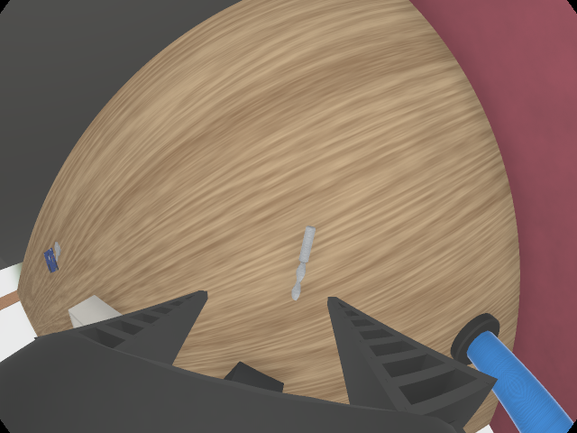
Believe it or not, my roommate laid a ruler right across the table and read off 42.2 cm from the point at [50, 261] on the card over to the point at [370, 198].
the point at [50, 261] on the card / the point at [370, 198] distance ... 42.2 cm
